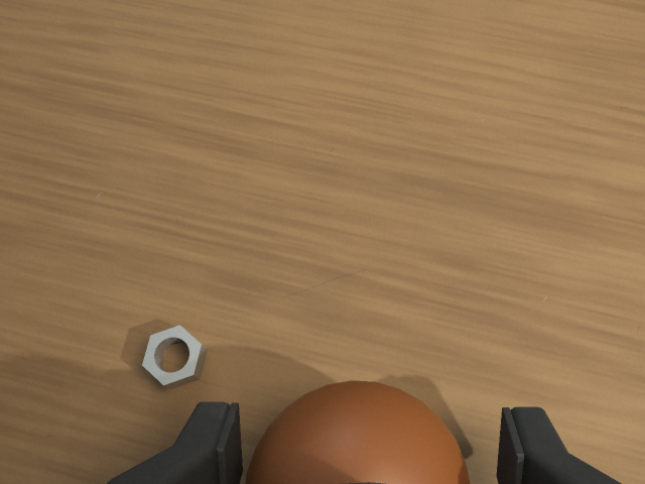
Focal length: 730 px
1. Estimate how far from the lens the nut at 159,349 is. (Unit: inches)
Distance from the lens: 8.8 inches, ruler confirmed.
8.8 inches
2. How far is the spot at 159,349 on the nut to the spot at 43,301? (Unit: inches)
1.7 inches
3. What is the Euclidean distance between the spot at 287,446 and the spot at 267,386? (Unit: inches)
2.2 inches
